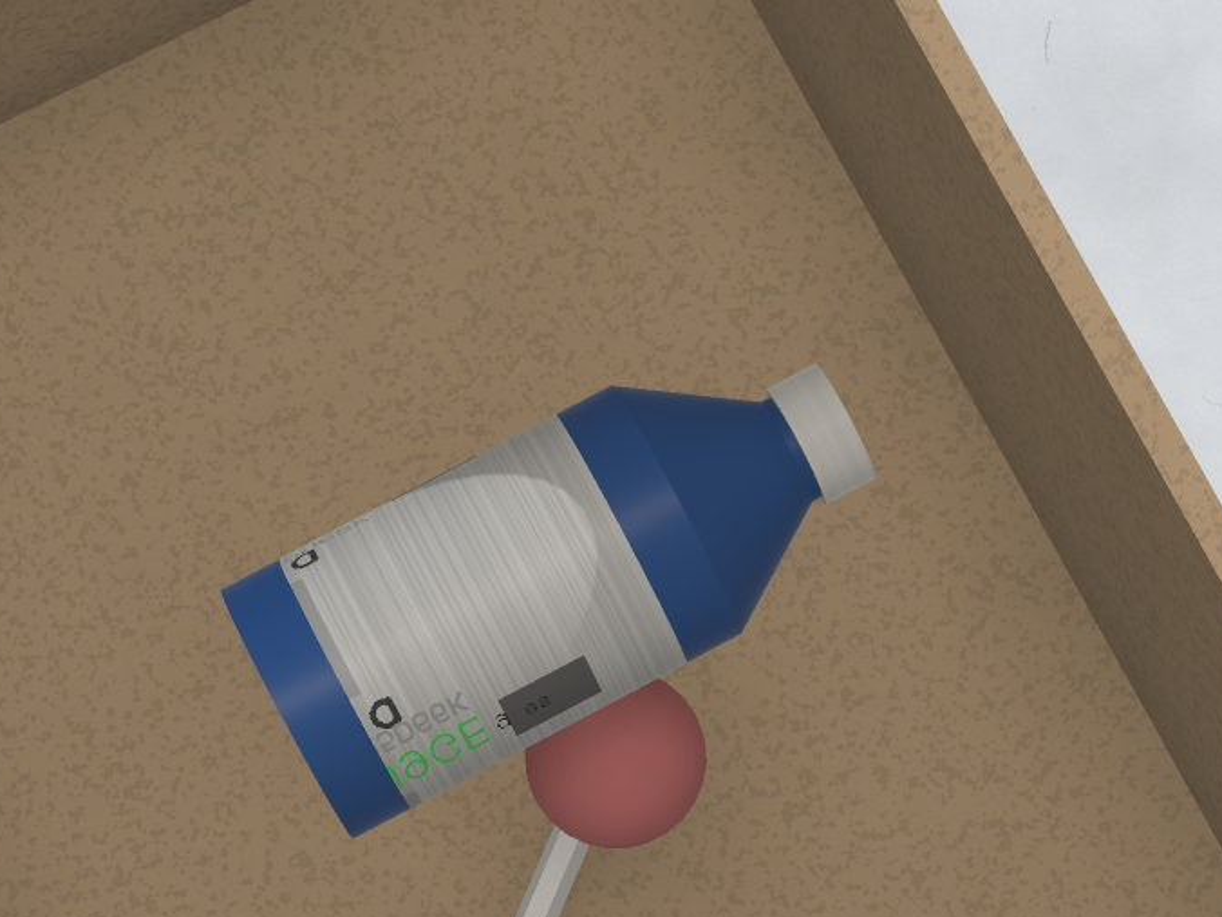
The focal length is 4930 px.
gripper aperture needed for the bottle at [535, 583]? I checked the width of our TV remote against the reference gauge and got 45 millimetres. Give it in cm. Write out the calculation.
Distance ≈ 112.0 cm
Opposite edges: (500, 443), (631, 691)
Apparent span = √((631 − 500)² + (691 − 443)²) = 280 px
True span = distance × apparent span ÷ focal length = 112.0 × 280 ÷ 4930 = 6.4 cm
